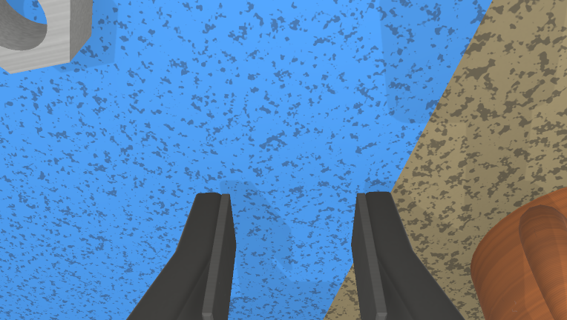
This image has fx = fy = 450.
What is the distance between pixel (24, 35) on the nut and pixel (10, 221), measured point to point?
81 millimetres
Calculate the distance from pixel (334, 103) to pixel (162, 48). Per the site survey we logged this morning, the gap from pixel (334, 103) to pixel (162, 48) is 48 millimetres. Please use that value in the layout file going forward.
48 millimetres
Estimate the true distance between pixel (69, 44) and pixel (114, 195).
65 millimetres
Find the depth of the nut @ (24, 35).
108 millimetres
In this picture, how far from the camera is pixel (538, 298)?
132 millimetres
